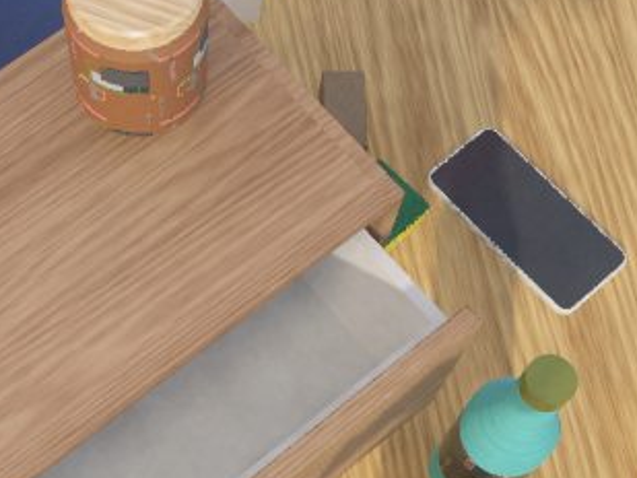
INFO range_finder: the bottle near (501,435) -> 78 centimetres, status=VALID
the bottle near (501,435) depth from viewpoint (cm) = 78
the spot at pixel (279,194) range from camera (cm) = 65.7
